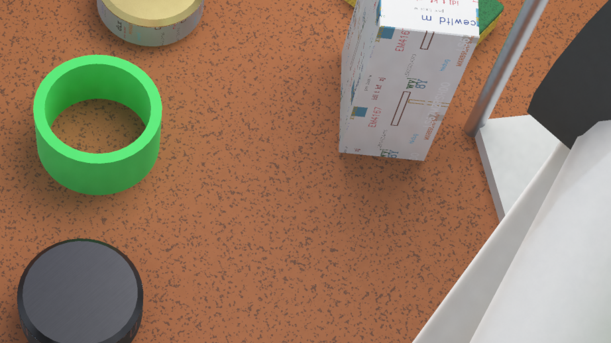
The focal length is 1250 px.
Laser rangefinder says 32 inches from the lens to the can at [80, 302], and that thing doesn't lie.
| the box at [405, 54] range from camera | 32.3 inches |
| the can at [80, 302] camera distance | 32 inches |
